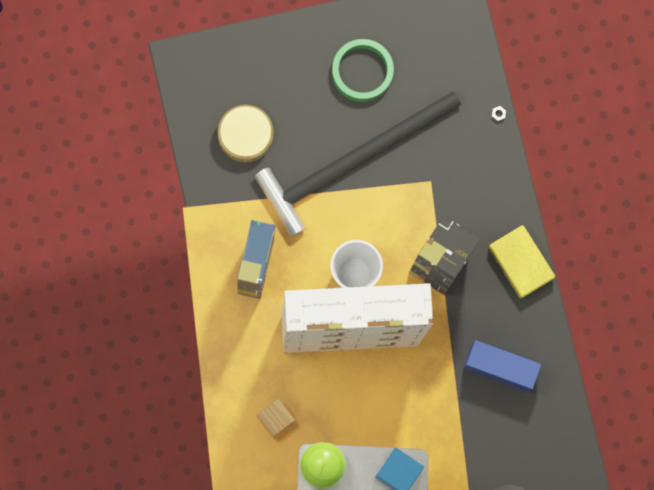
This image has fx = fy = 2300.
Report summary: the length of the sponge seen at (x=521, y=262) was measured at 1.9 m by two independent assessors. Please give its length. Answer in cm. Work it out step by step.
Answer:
1.9 m can't be right, so I'll go by the picture.
Depth ≈ 349.4 cm
Opposite edges: (505, 236), (537, 288)
Size in pixels = √((537 − 505)² + (288 − 236)²) = 61 px
Real size = depth × size in pixels ÷ focal length = 349.4 × 61 ÷ 2300 = 9.3 cm
